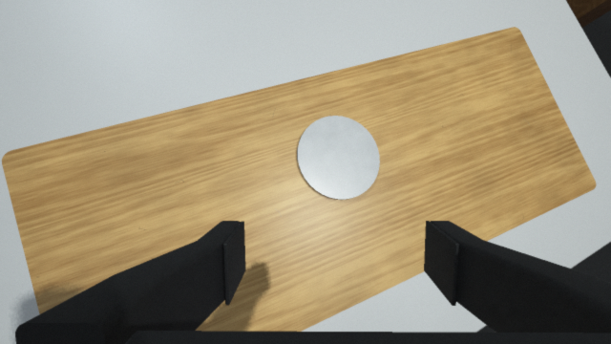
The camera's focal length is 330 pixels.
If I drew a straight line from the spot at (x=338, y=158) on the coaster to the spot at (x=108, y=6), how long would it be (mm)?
292 millimeters.

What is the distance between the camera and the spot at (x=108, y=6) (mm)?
348 millimeters.

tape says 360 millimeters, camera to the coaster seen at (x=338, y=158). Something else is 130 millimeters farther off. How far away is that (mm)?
490 millimeters.

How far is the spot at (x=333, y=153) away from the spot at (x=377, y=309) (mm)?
168 millimeters.

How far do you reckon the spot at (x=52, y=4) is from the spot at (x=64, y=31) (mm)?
32 millimeters.

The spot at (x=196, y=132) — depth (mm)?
335 millimeters.

